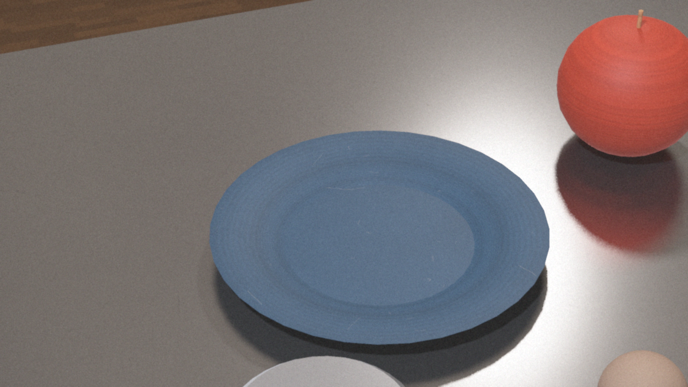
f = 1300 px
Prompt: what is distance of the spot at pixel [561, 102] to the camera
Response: 735 mm

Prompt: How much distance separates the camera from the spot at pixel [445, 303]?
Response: 635 mm

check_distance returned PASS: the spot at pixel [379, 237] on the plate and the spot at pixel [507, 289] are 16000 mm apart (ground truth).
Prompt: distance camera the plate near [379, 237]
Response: 686 mm

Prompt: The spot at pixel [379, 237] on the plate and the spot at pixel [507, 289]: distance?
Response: That 16000 mm doesn't fit this picture. I'd estimate 82 mm.

